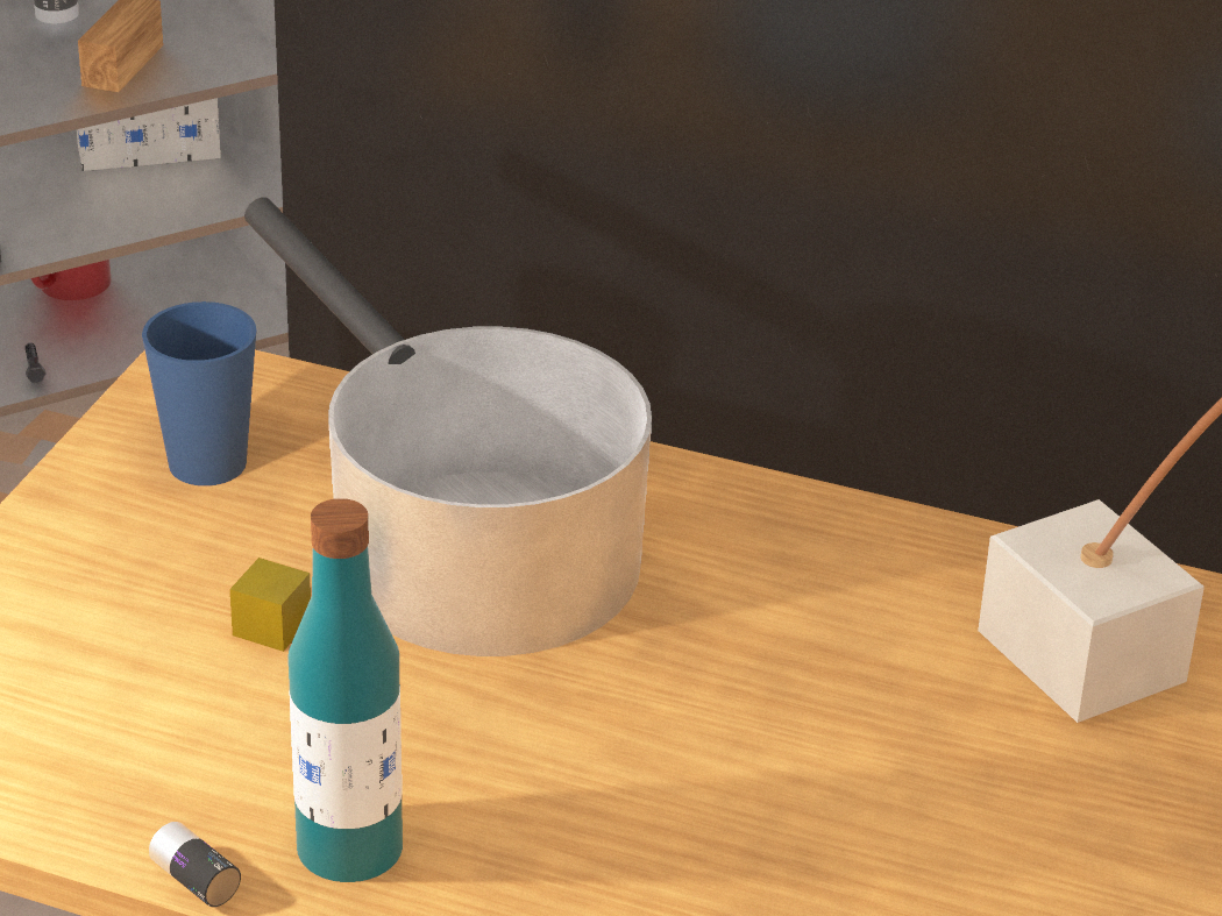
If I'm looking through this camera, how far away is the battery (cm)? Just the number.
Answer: 158
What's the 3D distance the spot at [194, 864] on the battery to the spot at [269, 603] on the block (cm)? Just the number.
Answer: 22
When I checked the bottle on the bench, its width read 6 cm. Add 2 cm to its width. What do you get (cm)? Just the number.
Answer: 8
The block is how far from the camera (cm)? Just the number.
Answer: 179
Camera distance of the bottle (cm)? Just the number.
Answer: 157
